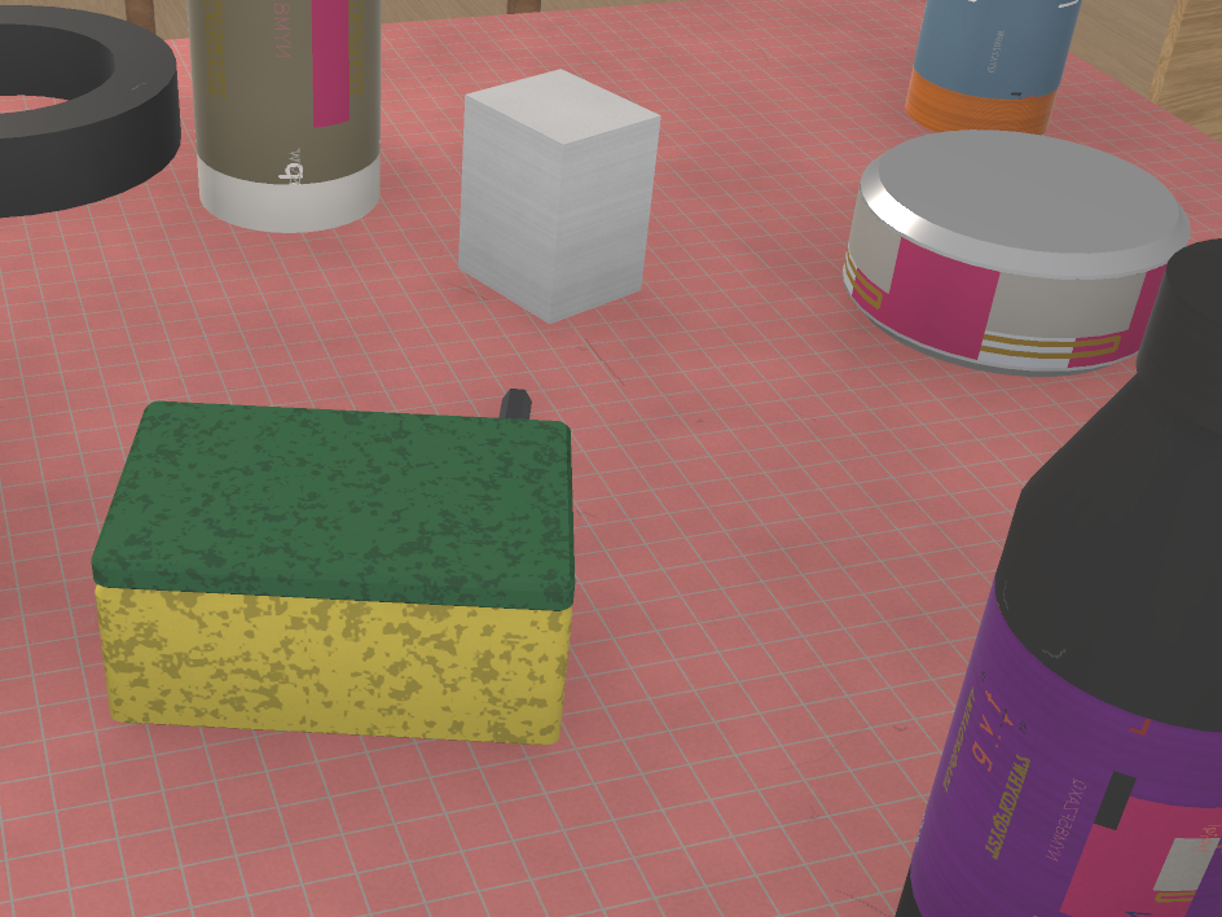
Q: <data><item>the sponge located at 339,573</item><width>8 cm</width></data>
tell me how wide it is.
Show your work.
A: Physical span = 8.0 cm (your figure)
Answer: 8.0 cm
